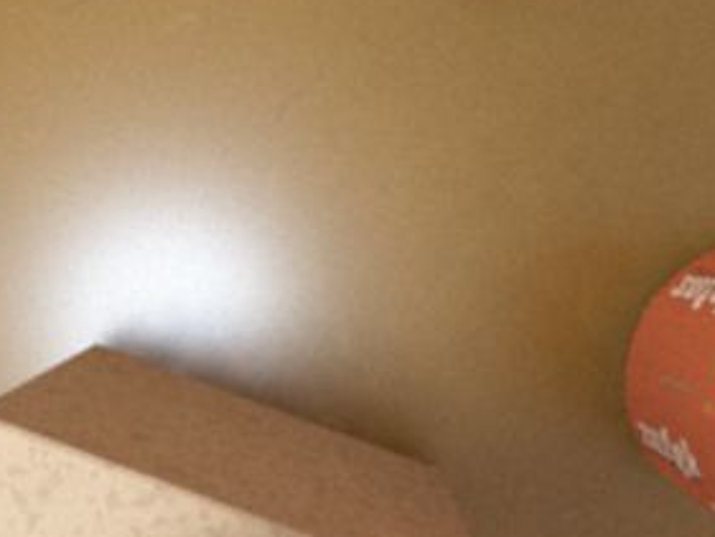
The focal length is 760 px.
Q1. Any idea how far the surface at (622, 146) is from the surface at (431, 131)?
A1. The distance is about 4.4 cm.

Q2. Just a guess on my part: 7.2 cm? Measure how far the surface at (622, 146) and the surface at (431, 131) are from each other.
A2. approx 4.4 cm

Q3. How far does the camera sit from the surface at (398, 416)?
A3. Looks like 19 cm.

